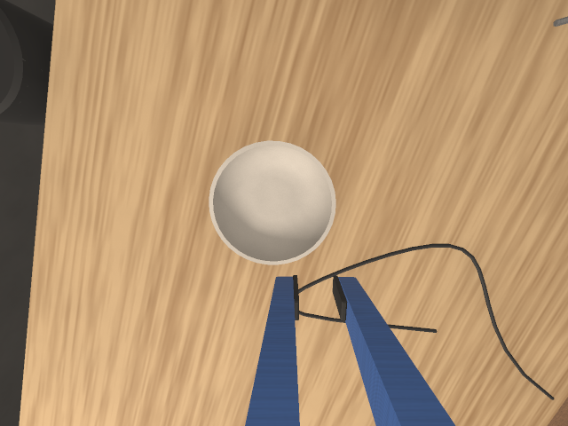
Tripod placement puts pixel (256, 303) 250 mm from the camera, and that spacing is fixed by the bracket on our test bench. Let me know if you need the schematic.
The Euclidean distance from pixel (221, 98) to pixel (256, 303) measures 178 mm.
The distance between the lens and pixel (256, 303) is 250 mm.
